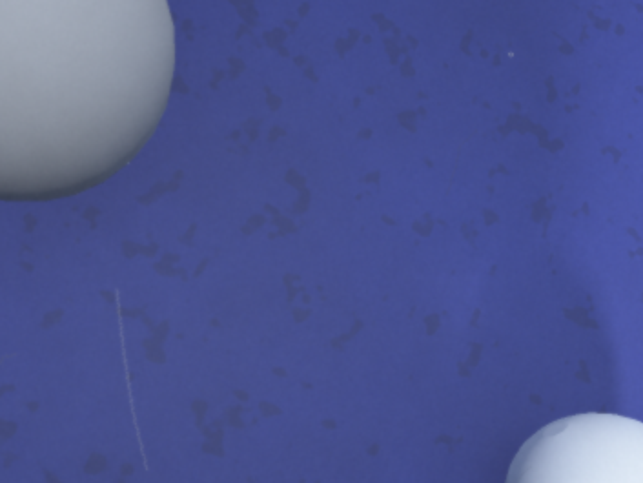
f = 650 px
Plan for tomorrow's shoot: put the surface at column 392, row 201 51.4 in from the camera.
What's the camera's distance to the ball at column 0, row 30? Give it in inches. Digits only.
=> 2.7
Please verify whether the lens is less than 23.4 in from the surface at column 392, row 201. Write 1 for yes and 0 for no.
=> 1
